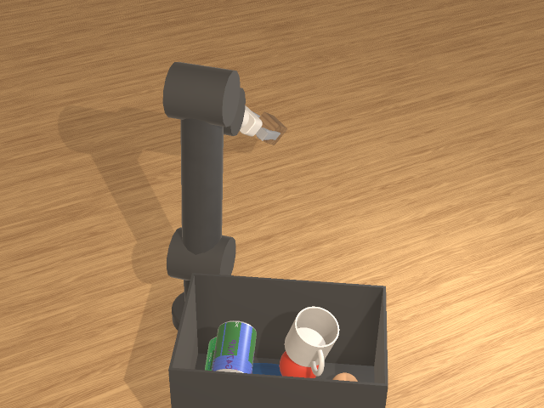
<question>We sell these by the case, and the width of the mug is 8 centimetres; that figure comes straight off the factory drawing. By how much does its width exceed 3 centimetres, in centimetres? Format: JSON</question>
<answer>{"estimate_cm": 5}</answer>
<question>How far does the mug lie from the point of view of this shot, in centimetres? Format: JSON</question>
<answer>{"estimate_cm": 170}</answer>
